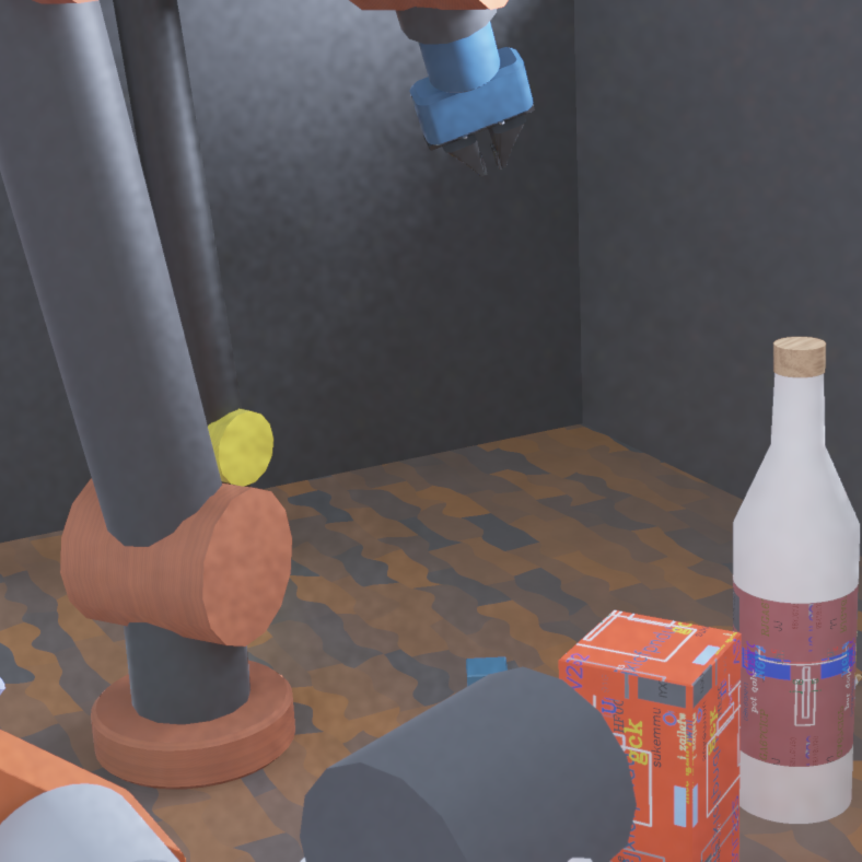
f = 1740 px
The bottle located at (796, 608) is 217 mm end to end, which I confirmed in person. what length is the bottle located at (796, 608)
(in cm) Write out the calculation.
True span = 21.7 cm (from the question)
Answer: 21.7 cm
